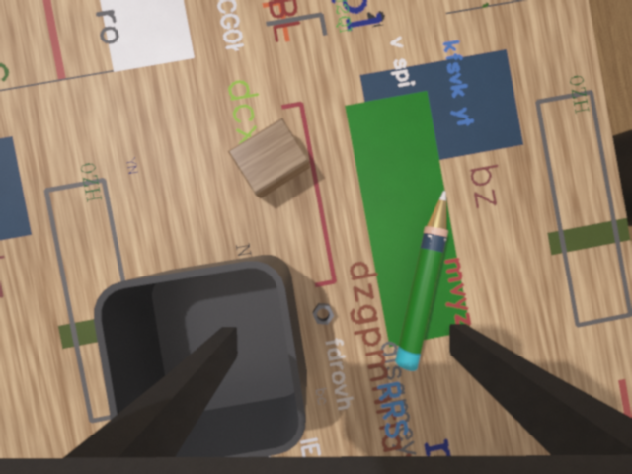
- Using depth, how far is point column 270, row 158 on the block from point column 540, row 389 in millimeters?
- 158 mm.
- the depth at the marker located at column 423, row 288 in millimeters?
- 171 mm.
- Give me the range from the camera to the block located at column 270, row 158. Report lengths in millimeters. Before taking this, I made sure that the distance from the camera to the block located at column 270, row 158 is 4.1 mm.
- It looks closer to 163 mm, so I'd double-check that 4.1 mm.
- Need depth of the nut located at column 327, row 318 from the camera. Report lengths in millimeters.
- 180 mm.
